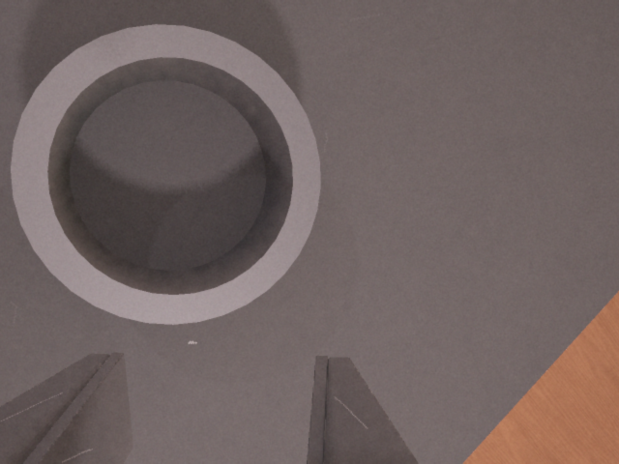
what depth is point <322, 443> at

Its depth is about 65 millimetres.

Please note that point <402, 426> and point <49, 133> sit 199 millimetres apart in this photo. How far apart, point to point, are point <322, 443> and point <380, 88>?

205 millimetres

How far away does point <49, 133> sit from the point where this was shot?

The camera is 171 millimetres from point <49, 133>.

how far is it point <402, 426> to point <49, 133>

I get 199 millimetres.

